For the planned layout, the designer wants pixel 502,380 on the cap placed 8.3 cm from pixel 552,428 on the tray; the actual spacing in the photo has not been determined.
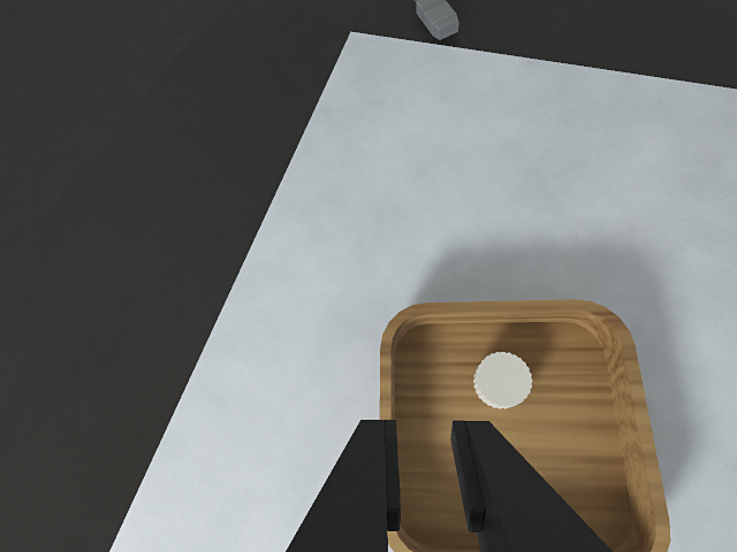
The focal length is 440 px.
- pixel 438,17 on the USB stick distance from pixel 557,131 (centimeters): 11.5
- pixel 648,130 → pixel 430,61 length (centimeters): 14.2
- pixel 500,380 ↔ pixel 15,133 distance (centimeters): 195.2
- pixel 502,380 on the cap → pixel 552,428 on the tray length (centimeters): 3.5
